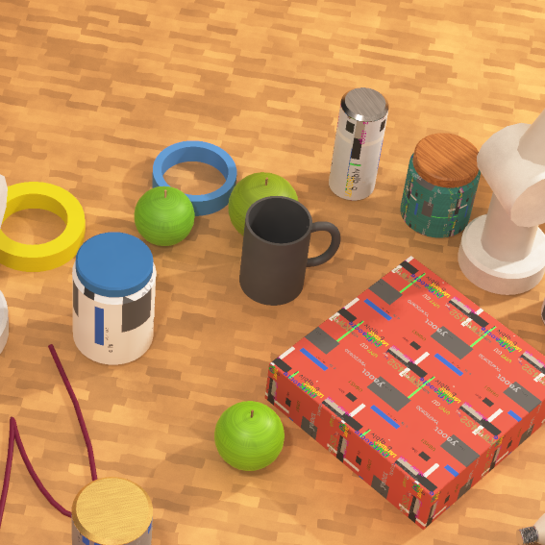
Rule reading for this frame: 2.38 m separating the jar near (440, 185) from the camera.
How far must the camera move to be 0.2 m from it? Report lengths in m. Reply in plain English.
That would be 2.18 m.
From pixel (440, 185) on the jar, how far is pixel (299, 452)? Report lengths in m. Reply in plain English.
Straight line: 0.43 m.
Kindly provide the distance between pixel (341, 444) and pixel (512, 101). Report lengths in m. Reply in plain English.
Straight line: 0.72 m.
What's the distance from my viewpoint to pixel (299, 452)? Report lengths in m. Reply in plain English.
That's 2.2 m.
